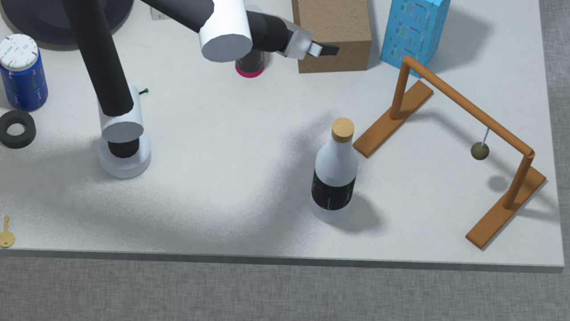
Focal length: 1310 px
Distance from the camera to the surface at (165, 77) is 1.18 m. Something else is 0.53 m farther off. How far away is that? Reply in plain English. It works out to 1.71 m.
